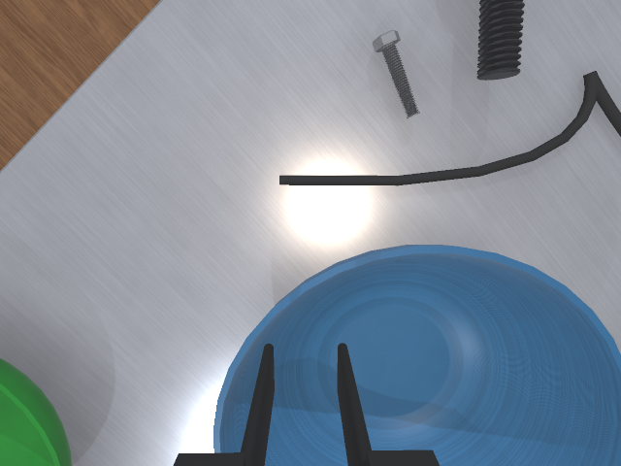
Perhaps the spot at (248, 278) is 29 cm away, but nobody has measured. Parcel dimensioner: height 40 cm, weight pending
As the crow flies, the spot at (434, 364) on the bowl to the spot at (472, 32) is 19.4 cm.
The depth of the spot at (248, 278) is 22.2 cm.
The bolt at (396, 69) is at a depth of 19 cm.
